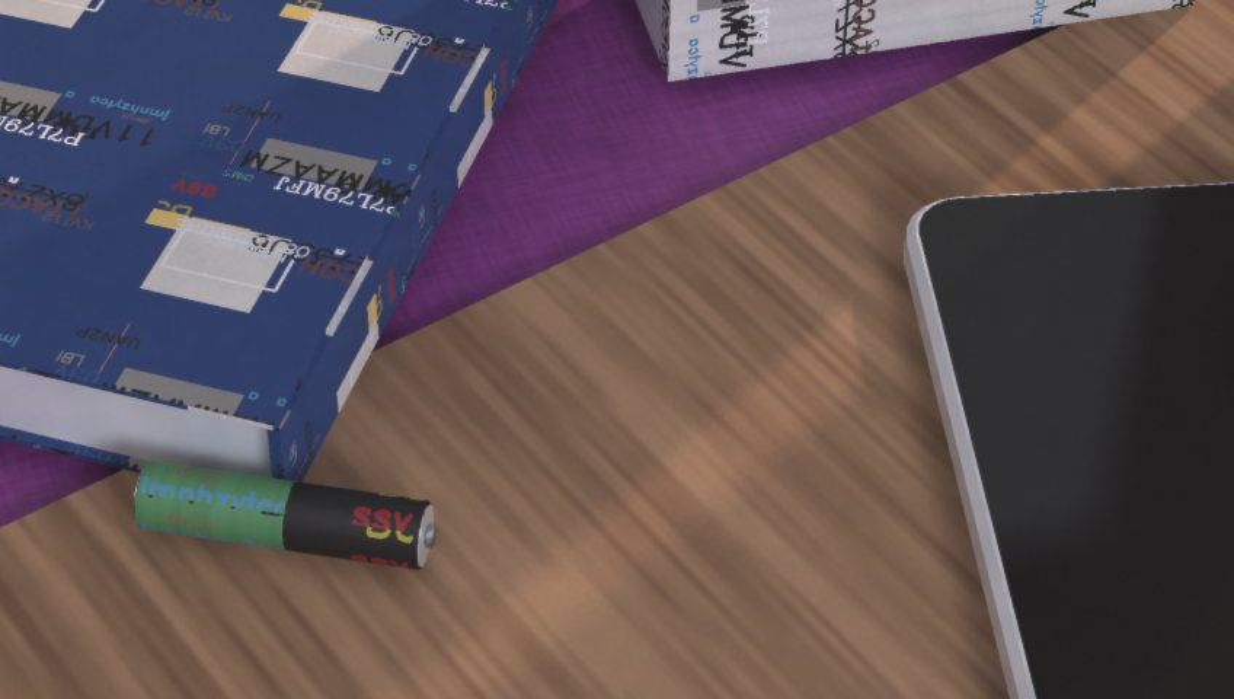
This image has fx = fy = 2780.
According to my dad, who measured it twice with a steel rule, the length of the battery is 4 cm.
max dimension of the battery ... 4 cm
